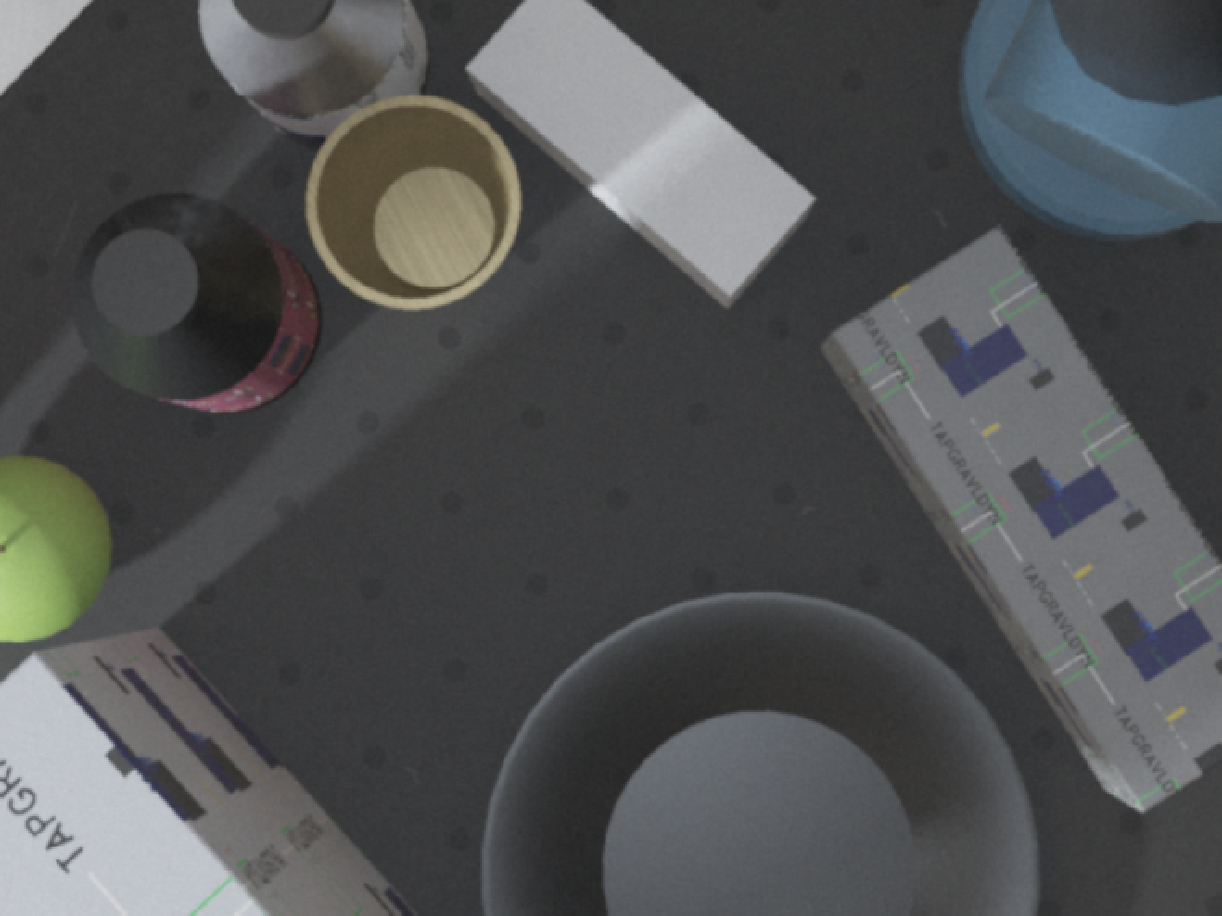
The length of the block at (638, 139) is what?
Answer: 11.3 cm
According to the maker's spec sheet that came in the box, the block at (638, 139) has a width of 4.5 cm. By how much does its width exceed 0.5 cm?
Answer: 4 cm
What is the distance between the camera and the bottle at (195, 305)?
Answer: 98.8 cm
